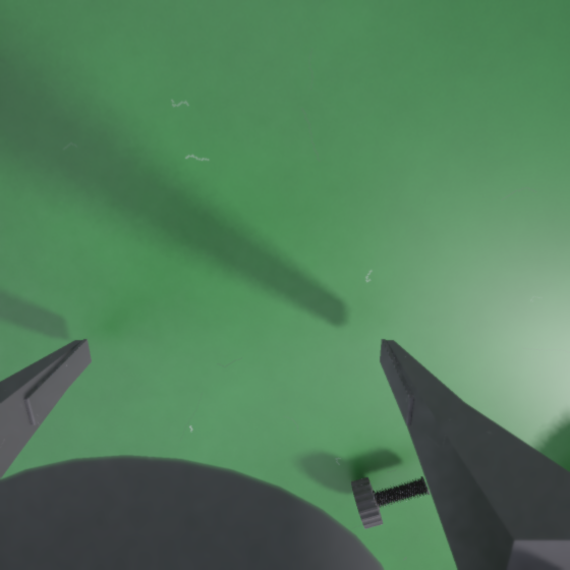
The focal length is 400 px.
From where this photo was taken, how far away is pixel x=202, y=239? approximately 144 millimeters
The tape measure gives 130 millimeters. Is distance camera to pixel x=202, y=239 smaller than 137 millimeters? yes
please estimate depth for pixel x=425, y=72 approximately 115 millimeters
